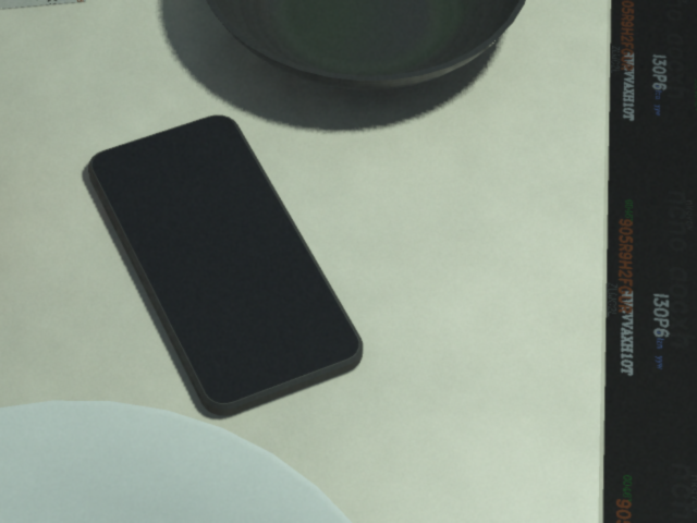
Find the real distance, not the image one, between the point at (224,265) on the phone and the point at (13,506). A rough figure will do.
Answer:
Just about 14 cm.
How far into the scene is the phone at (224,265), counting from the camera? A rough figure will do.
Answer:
Approximately 76 cm.
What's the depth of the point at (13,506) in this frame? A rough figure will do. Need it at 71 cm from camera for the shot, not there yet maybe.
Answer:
68 cm.
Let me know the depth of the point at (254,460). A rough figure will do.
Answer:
I'd say 68 cm.
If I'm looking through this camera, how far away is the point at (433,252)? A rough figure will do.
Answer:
Its depth is about 78 cm.
